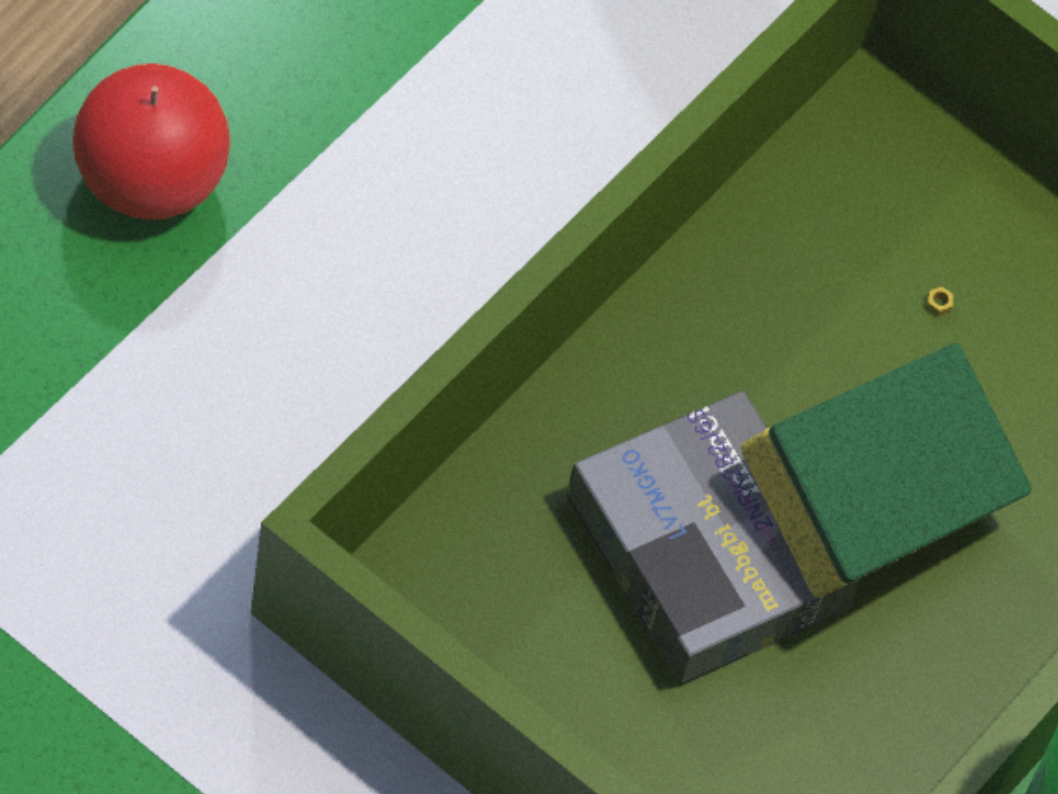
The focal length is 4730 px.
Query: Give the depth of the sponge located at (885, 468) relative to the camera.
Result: 178 centimeters.
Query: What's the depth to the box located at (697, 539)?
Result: 178 centimeters.
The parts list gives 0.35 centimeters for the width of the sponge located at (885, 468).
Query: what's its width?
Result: I think there's been a mix-up: it looks like 6 centimeters, not 0.35 centimeters.
